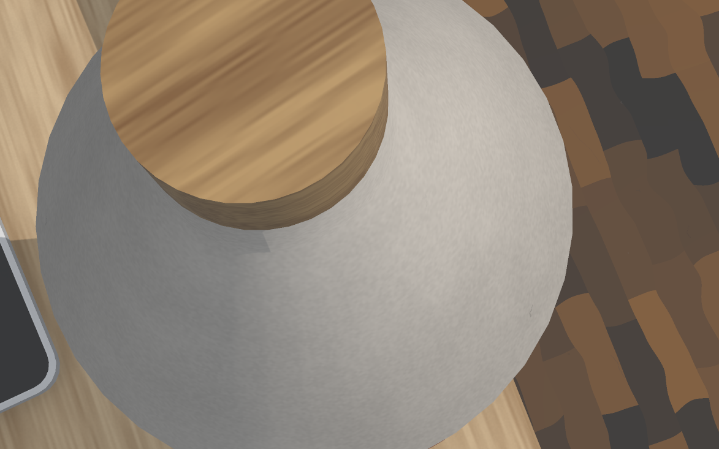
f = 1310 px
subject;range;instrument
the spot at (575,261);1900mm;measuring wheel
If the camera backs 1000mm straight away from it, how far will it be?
That comes to 2900mm.
